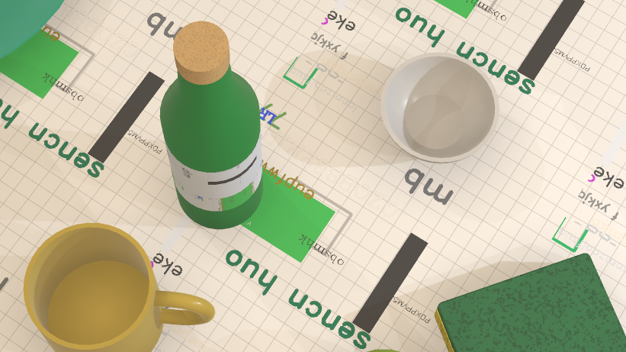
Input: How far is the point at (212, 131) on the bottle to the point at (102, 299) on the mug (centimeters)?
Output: About 18.6 cm.
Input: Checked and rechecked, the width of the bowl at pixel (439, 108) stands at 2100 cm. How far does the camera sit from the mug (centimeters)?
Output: About 91.5 cm.
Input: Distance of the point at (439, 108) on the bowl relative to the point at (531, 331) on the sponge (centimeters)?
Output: About 17.4 cm.
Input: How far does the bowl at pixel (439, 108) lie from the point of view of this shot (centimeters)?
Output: About 95.9 cm.
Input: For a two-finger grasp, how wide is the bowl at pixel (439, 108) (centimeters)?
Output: I think there's been a mix-up: it looks like 8 cm, not 2100 cm.
